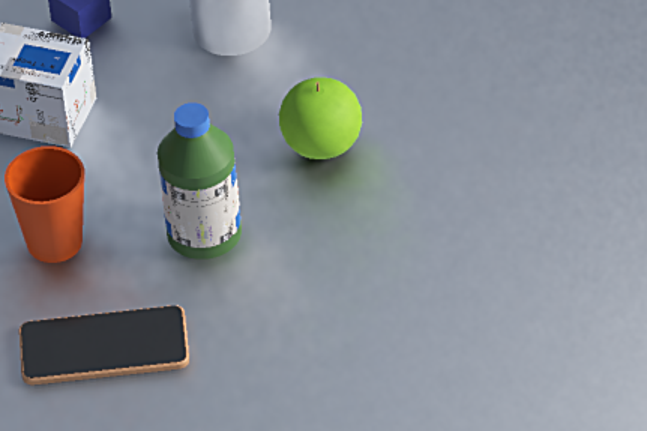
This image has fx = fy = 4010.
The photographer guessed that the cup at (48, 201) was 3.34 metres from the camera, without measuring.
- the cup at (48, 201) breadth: 0.06 metres
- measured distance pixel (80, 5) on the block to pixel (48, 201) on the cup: 0.3 metres
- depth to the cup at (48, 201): 3.48 metres
